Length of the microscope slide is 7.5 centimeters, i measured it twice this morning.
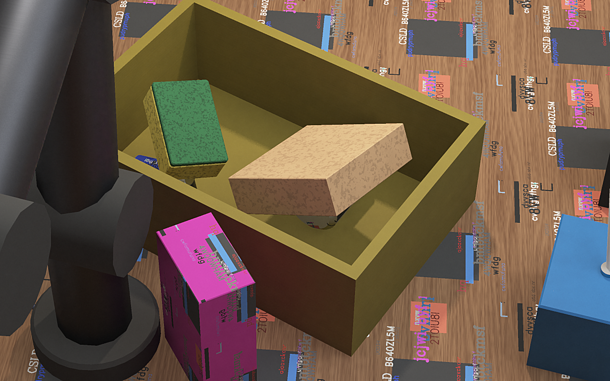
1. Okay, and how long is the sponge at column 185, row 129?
11 centimeters
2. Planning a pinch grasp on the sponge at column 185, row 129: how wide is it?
7 centimeters
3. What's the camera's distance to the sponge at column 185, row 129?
159 centimeters
